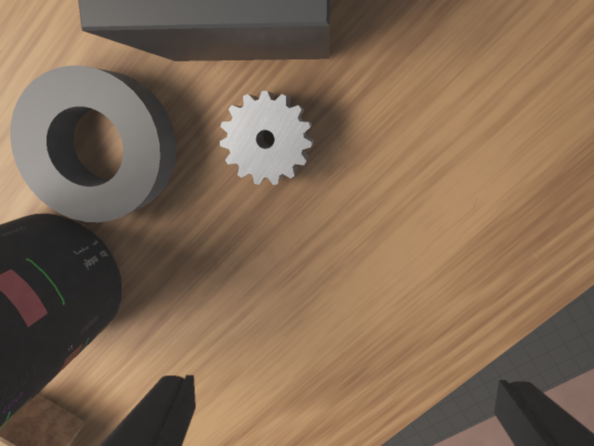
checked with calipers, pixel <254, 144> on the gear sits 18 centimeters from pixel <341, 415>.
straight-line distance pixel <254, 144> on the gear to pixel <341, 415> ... 18 centimeters
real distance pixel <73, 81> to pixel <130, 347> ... 16 centimeters
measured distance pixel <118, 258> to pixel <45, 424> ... 12 centimeters
